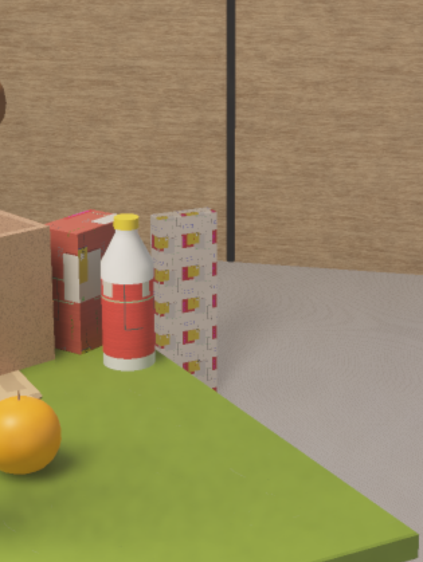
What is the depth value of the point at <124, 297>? Close to 1.6 meters.
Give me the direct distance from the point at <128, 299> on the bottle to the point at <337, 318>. It's about 2.87 meters.
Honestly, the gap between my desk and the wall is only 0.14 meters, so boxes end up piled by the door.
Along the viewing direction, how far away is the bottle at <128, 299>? Depth: 1.6 meters.
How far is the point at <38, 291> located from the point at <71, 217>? Somewhere around 0.13 meters.
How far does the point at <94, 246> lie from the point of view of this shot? The camera is 1.67 meters from the point at <94, 246>.
